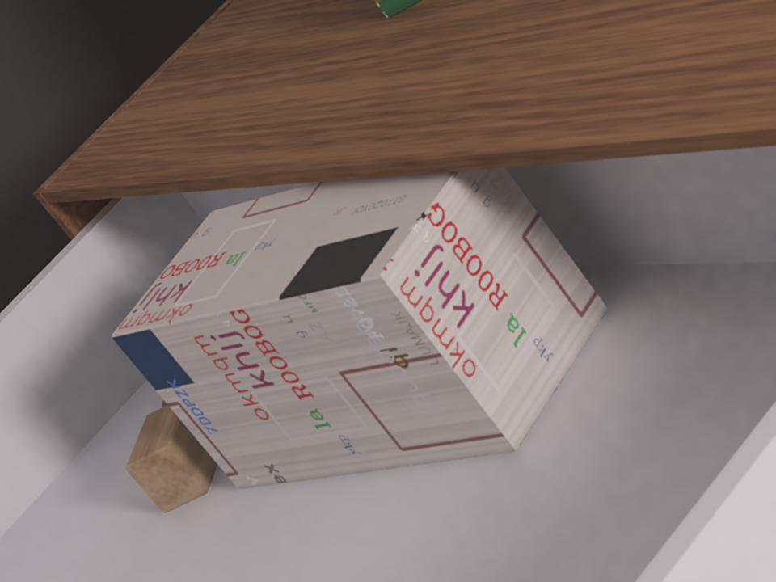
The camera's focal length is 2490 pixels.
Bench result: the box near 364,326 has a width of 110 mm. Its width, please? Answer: 110 mm
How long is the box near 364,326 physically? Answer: approximately 186 mm
